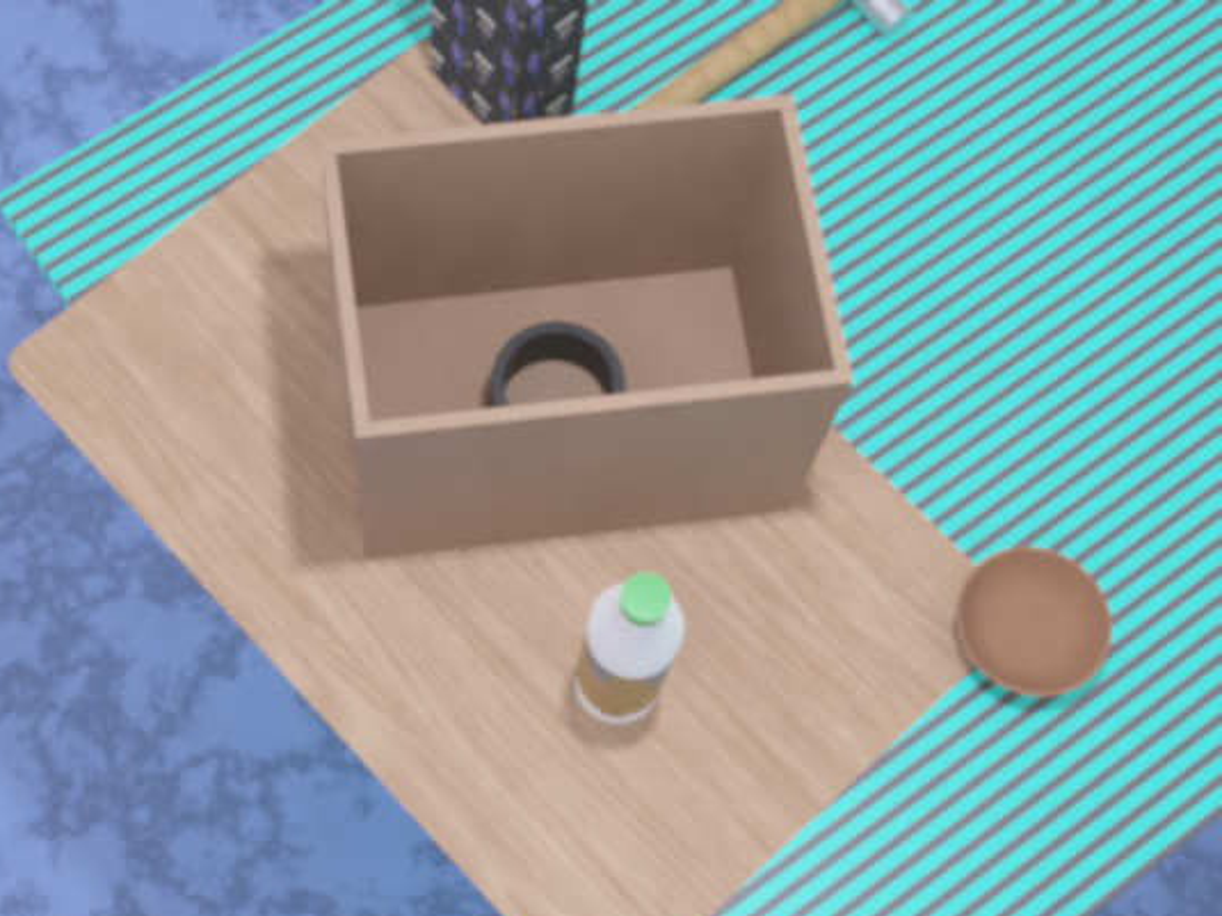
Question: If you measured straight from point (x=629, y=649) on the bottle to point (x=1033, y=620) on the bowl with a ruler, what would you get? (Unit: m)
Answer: Approximately 0.33 meters.

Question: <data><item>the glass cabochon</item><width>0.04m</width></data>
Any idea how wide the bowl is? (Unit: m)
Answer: That'd be about 0.1 meters.

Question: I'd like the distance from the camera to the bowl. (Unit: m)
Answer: It's 1.42 meters away.

